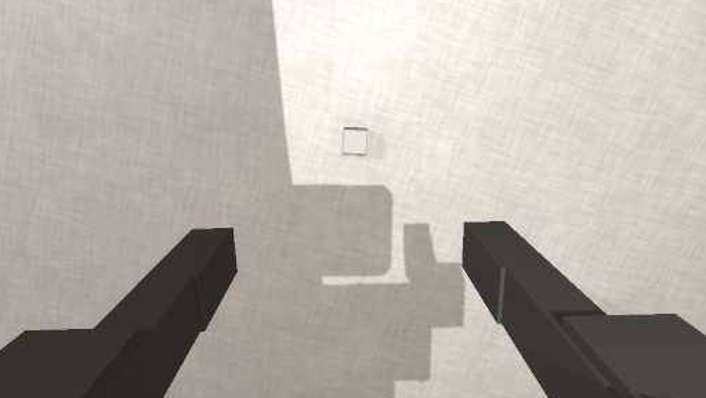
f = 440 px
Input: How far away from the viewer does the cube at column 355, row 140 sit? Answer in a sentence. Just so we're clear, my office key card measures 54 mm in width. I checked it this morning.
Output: The z-distance from the camera to the cube at column 355, row 140 is 355 mm.
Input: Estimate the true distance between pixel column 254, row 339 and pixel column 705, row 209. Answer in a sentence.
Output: Between pixel column 254, row 339 and pixel column 705, row 209, the distance is 437 mm.
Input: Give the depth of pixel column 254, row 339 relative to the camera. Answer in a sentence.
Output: The distance between the lens and pixel column 254, row 339 is 431 mm.
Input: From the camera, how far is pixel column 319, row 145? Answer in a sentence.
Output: The distance between the lens and pixel column 319, row 145 is 376 mm.
